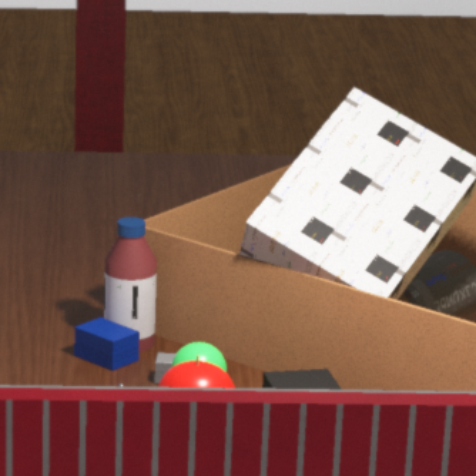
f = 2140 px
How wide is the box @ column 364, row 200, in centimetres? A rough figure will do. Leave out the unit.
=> 17
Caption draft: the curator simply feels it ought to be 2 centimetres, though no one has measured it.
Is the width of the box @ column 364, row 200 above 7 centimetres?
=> yes
